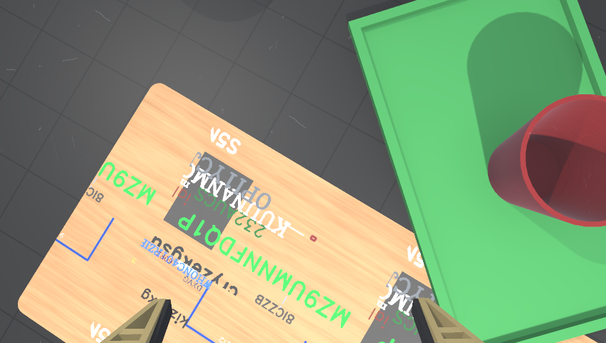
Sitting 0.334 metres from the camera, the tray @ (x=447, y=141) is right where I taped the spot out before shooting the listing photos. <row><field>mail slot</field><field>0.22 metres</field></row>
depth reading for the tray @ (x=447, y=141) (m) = 0.334
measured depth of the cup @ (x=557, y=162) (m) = 0.324
